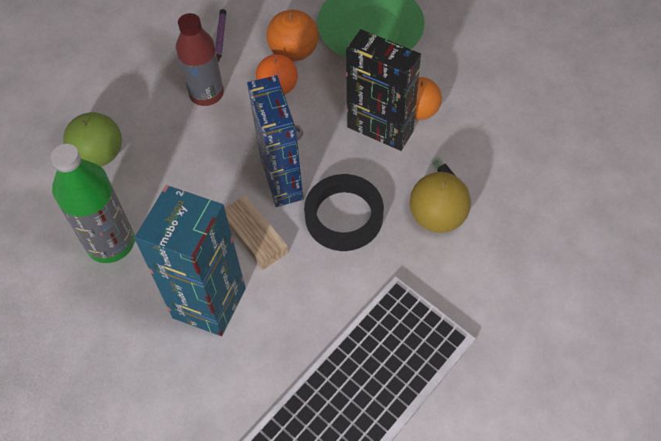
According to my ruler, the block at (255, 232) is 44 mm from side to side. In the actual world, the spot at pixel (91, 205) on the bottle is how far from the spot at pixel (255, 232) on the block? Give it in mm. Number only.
214
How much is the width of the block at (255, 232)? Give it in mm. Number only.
44
